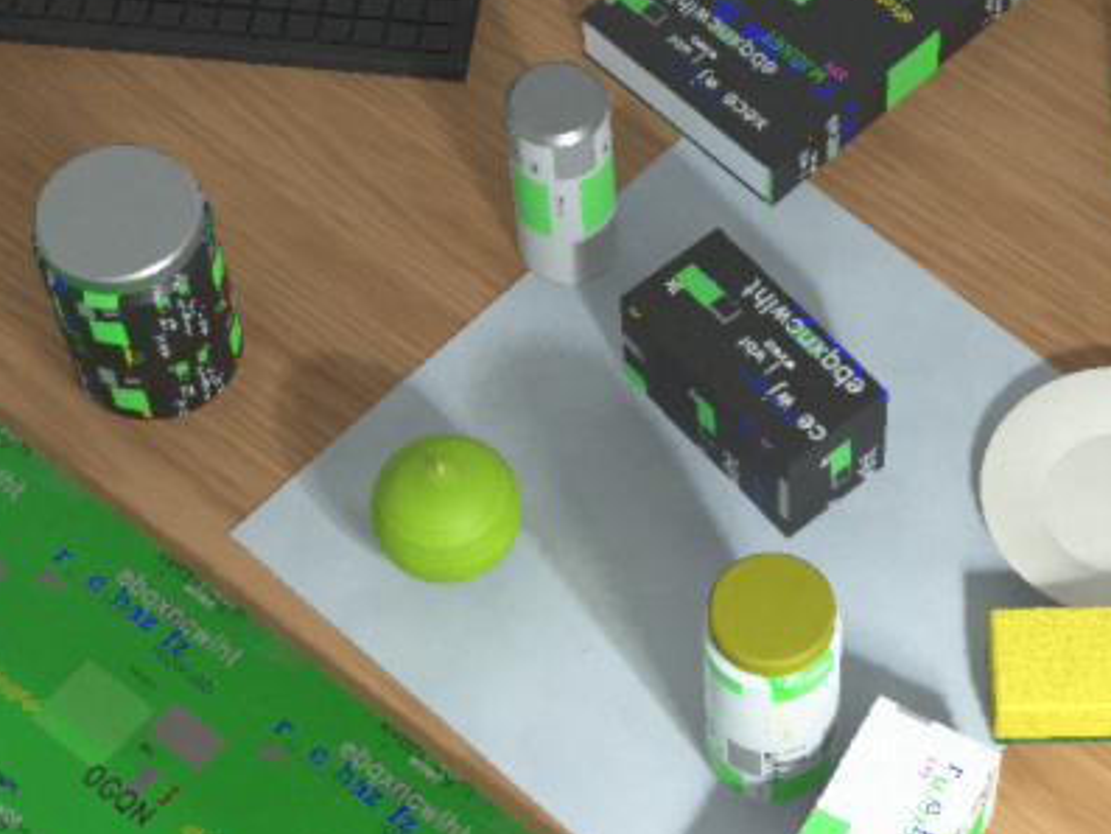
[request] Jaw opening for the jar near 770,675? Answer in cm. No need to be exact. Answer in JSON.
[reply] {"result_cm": 6}
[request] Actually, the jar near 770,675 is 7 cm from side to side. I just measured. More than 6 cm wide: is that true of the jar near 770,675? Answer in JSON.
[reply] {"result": true}
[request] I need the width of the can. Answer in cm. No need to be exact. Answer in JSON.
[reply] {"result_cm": 6}
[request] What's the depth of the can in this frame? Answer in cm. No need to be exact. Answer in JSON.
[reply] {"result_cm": 195}
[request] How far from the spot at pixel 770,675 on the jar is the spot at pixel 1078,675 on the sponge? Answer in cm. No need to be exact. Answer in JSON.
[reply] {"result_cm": 22}
